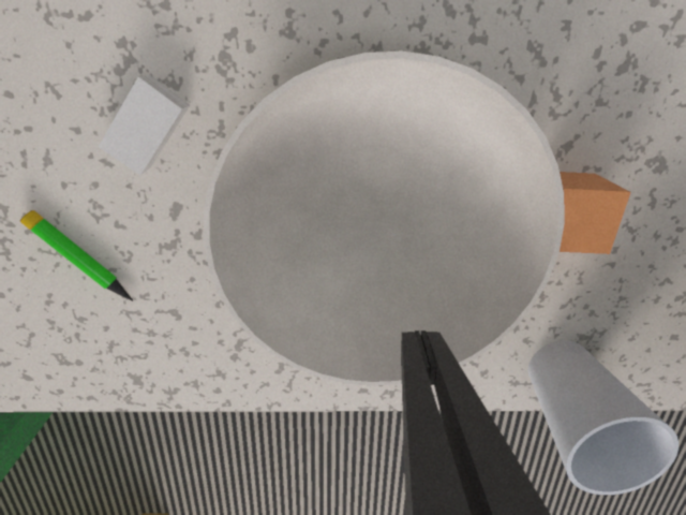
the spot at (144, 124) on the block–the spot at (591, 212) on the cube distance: 27.5 cm
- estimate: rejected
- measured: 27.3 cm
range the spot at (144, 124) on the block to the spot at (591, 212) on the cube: 27.3 cm
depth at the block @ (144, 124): 27 cm
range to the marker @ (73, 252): 31.3 cm
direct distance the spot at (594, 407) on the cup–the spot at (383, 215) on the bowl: 18.5 cm
